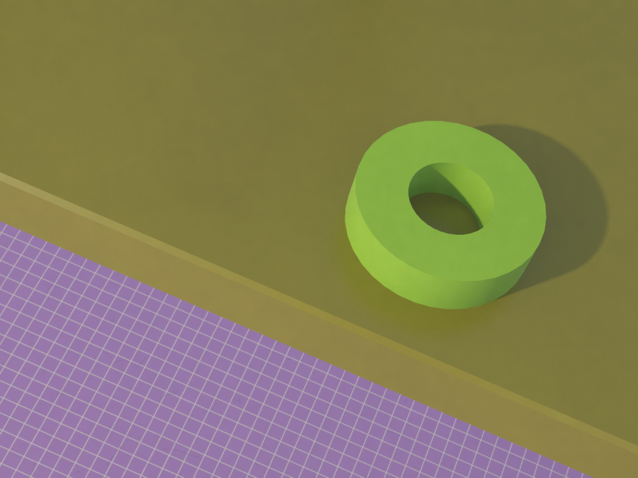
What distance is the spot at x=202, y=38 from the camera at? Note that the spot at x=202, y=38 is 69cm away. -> The spot at x=202, y=38 sits 69cm from the camera.
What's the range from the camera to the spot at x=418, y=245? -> The camera is separated from the spot at x=418, y=245 by 61.4cm.
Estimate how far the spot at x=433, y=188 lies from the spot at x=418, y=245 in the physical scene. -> Measured in 3D, the distance from the spot at x=418, y=245 to the spot at x=433, y=188 is 5.4cm.
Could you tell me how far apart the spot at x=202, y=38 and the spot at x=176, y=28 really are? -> A string stretched from the spot at x=202, y=38 to the spot at x=176, y=28 would measure 1.4cm.
